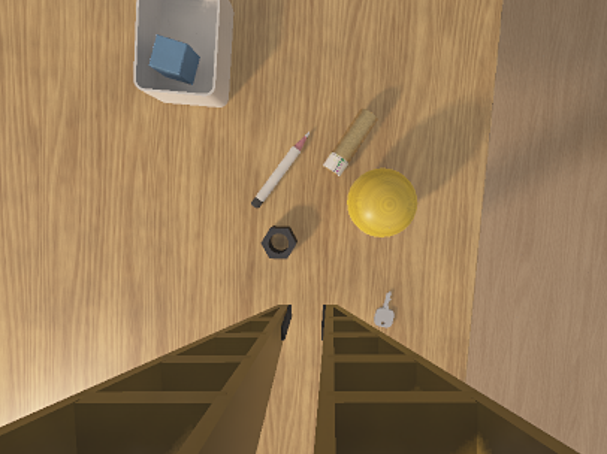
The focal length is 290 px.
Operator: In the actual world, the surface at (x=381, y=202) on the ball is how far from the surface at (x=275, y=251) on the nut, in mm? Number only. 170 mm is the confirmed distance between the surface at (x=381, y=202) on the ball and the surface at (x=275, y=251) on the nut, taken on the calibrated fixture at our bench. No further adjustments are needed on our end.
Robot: 170
